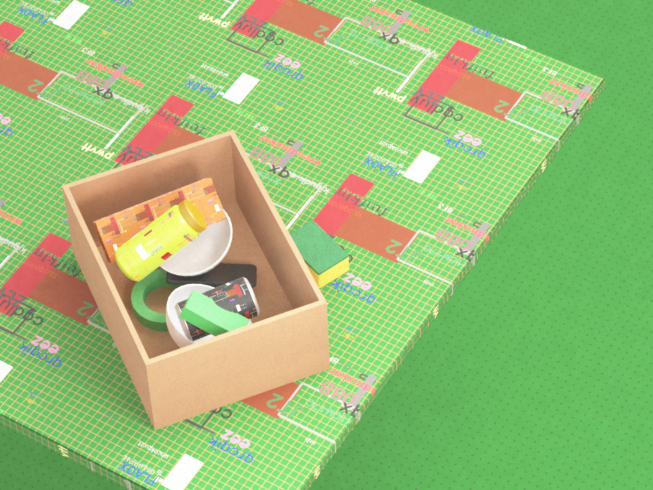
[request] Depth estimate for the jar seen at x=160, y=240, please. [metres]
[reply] approx. 3.9 metres
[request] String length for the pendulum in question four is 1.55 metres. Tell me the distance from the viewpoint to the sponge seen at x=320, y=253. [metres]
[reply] approx. 4.08 metres
